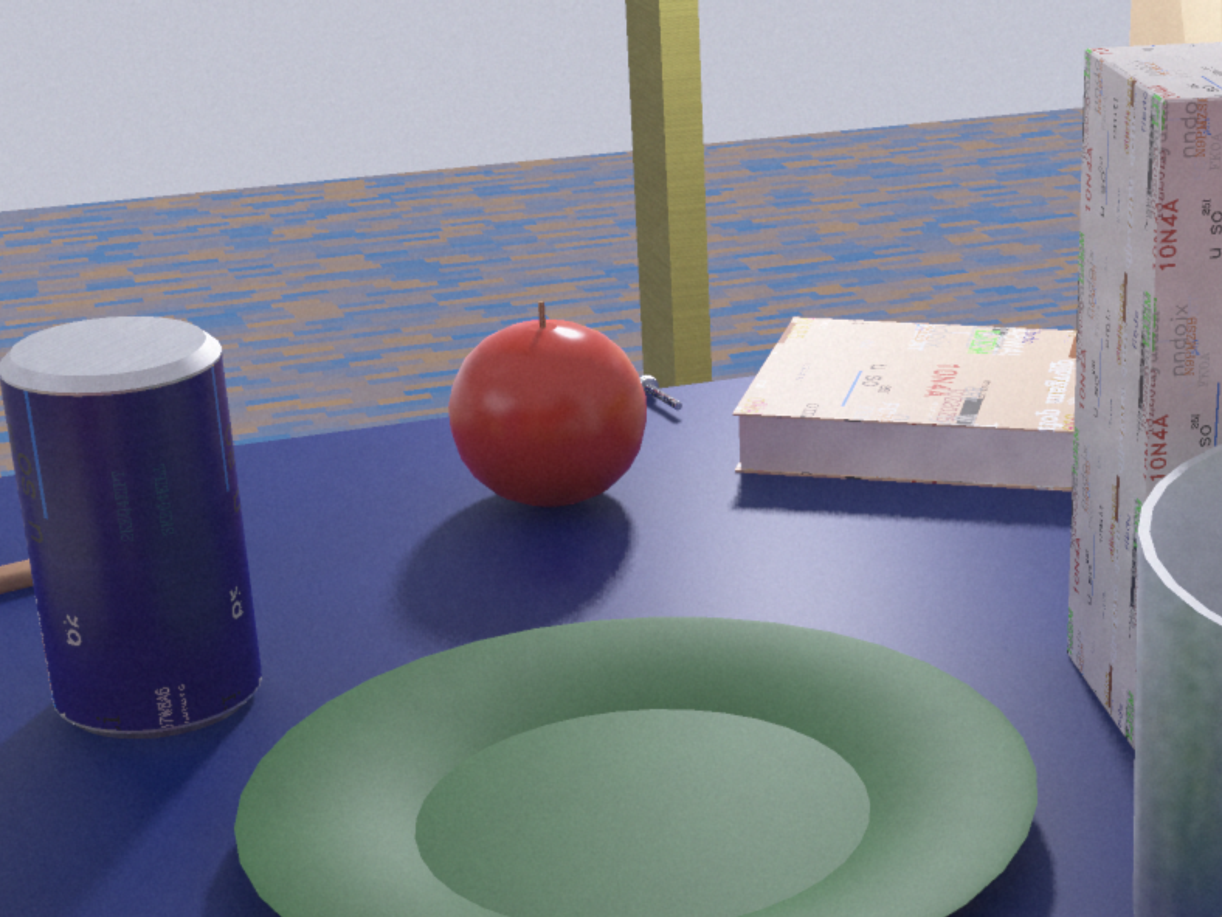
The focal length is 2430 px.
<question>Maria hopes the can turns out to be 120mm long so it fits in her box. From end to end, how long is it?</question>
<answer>132mm</answer>
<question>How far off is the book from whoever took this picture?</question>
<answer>991mm</answer>
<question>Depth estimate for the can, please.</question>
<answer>744mm</answer>
